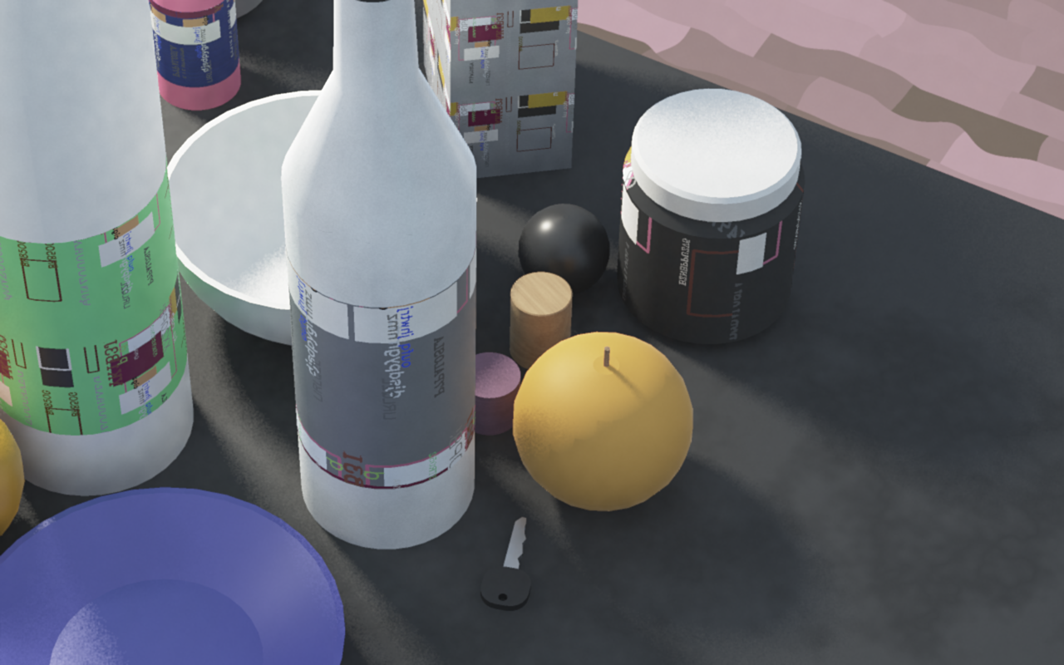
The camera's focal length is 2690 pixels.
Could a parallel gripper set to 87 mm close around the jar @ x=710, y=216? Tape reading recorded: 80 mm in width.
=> yes
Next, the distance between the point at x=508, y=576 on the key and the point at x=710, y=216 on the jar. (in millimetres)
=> about 182 mm
